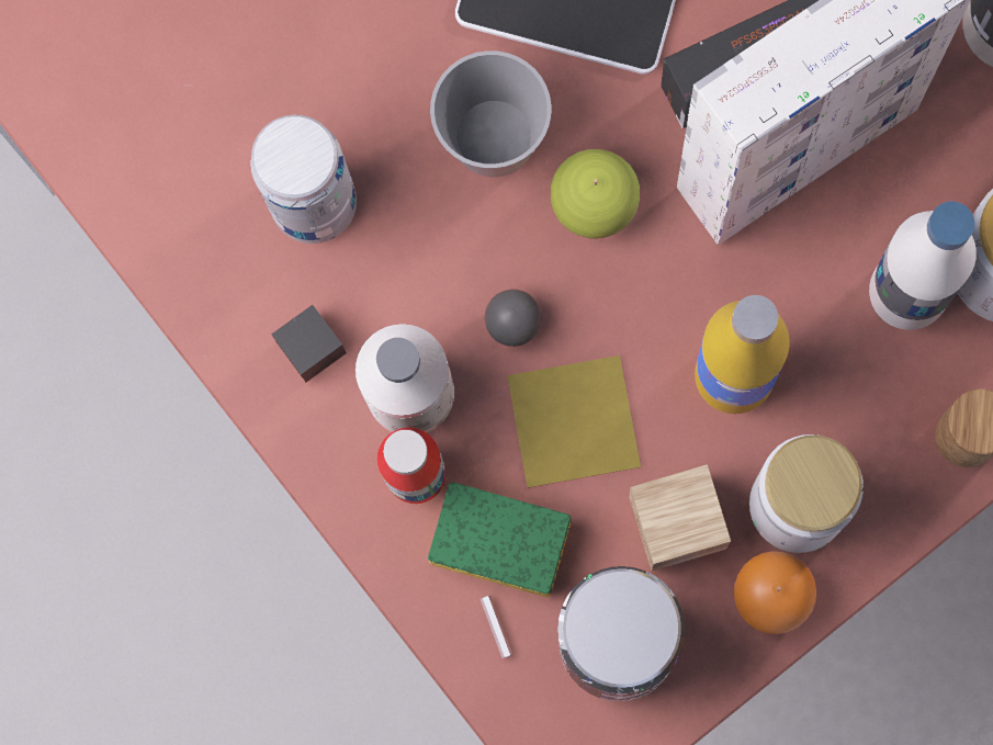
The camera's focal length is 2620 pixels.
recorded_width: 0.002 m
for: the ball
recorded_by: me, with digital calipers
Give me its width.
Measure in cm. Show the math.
0.002 m can't be right, so I'll go by the picture.
Depth ≈ 194.2 cm
Edge pixels: (485, 318), (541, 318)
Apparent size = 541 - 485 = 56 px
True size = depth × apparent size / focal length = 194.2 × 56 / 2620 = 4.2 cm
